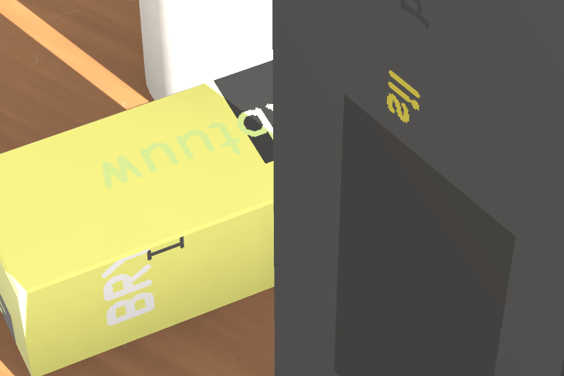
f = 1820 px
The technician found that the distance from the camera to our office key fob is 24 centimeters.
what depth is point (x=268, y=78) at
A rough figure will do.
51 centimeters

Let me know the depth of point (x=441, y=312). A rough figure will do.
37 centimeters

